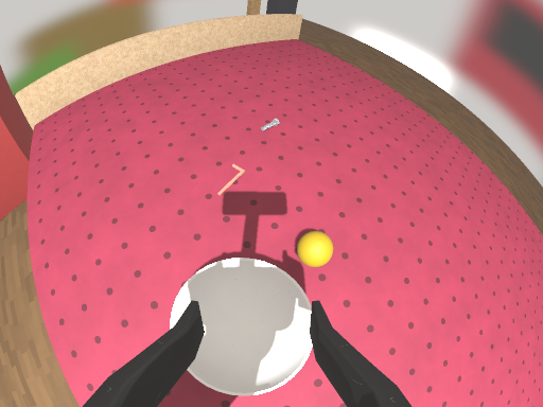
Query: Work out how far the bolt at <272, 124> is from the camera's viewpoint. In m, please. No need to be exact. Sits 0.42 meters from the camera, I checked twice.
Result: 0.42 meters.
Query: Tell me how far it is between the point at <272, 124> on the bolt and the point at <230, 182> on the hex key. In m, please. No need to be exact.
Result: 0.16 meters.
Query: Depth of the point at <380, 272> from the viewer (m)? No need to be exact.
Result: 0.28 meters.
